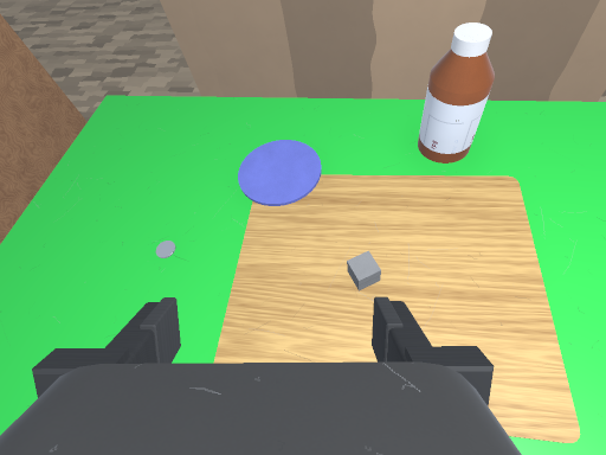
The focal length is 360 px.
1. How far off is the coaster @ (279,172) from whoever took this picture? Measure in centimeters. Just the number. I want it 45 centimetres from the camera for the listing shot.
41.7
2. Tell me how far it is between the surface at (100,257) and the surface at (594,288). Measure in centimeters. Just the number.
47.6
